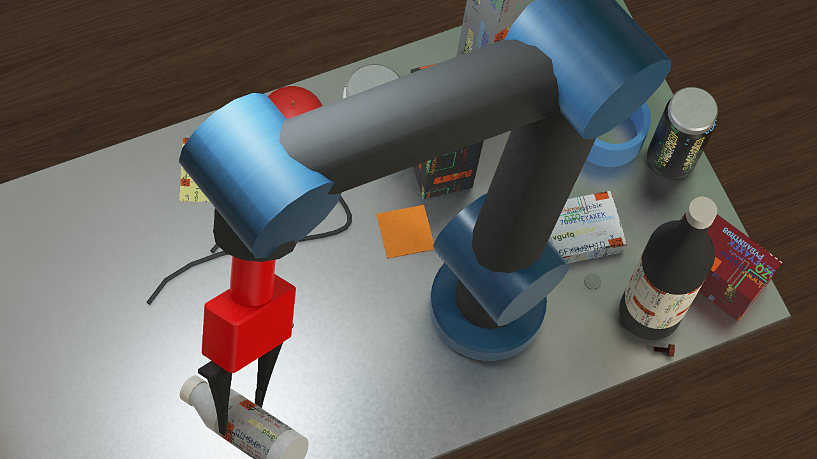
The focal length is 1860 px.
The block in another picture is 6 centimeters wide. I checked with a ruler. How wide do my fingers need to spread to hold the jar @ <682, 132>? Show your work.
Distance ~ 221.9 cm
Opposite edges: (659, 121), (706, 144)
Span in pixels = sqrt((706 - 659)**2 + (144 - 121)**2) = 52 px
Physical span = distance * span in pixels / focal length = 221.9 * 52 / 1860 = 6.2 cm
